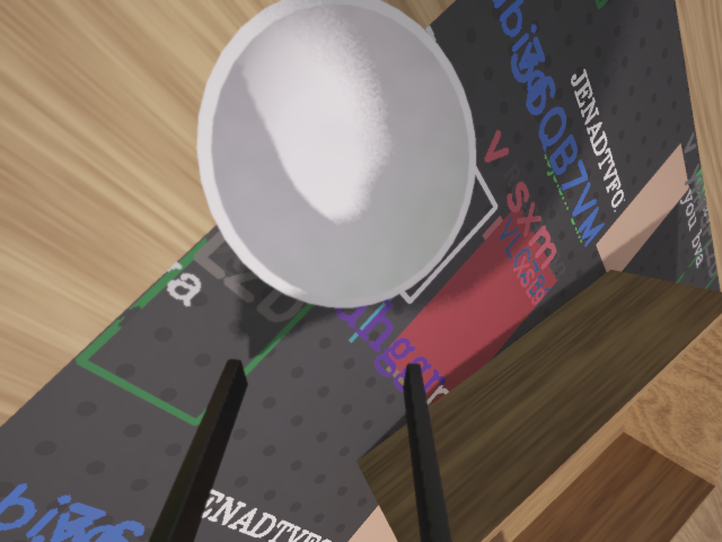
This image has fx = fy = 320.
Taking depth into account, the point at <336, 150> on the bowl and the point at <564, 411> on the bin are 5.8 inches apart.
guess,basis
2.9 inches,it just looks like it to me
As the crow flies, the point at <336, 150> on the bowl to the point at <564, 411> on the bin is 5.8 inches.
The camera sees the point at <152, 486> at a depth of 4.7 inches.
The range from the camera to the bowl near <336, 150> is 4.5 inches.
